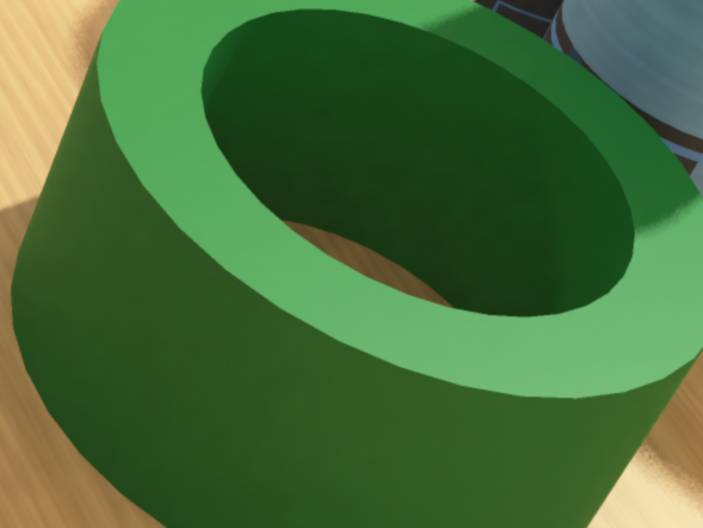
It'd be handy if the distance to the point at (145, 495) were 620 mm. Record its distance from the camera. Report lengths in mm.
Around 332 mm
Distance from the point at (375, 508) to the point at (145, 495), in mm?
Around 37 mm
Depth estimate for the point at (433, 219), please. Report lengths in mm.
Around 400 mm
